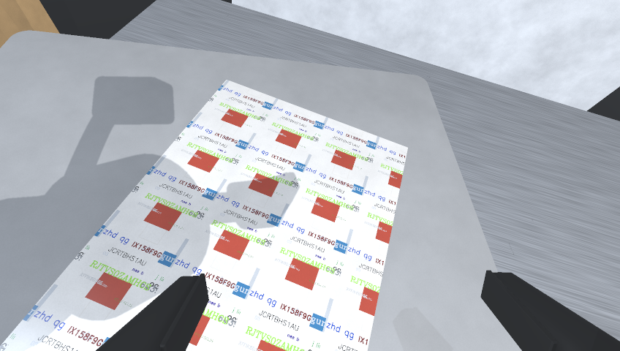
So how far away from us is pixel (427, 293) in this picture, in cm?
22 cm
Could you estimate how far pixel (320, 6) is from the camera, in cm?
56.5 cm
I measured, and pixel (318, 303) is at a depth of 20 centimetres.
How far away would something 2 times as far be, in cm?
40 cm
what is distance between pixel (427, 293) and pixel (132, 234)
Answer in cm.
22.3 cm
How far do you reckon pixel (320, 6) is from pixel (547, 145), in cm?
45.2 cm
